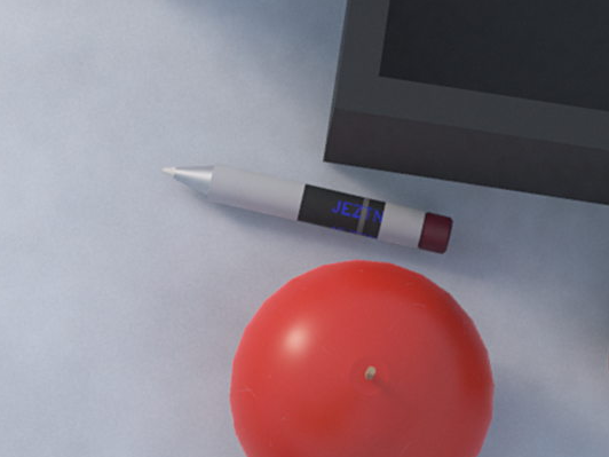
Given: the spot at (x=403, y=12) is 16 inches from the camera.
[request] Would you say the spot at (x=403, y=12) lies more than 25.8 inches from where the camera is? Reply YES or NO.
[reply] NO
